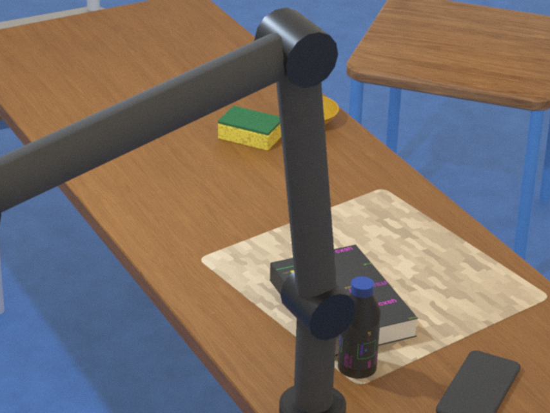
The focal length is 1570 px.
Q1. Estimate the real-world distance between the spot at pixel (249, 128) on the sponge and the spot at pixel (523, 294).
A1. 0.58 m or so.

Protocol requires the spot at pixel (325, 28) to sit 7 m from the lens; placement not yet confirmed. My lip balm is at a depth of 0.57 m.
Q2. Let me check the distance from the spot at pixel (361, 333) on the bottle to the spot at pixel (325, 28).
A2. Around 2.54 m.

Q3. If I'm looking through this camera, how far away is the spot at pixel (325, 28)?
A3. Estimated at 4.5 m.

